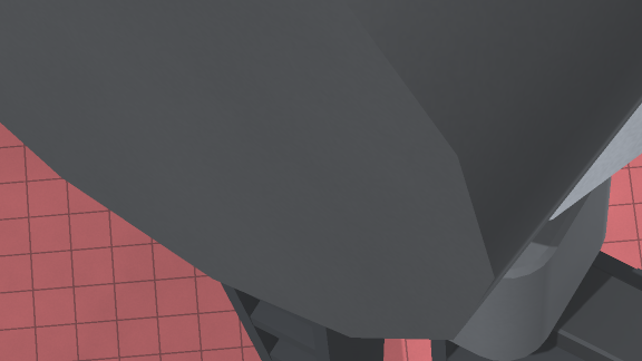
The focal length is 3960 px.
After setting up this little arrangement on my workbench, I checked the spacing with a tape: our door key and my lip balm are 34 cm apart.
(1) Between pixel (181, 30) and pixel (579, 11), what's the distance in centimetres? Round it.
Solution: 5
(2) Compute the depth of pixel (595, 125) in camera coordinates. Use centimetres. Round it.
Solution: 44
